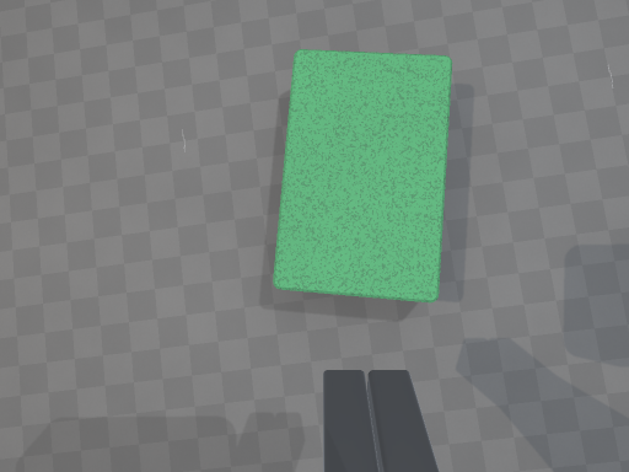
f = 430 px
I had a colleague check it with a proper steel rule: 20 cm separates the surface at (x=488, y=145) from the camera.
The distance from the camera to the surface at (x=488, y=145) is 20 cm.
